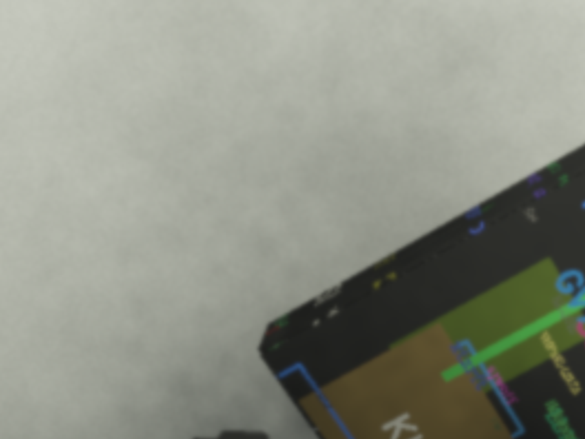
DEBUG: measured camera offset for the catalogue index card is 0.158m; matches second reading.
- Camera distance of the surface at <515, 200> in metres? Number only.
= 0.166
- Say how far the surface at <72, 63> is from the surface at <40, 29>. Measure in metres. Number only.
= 0.008
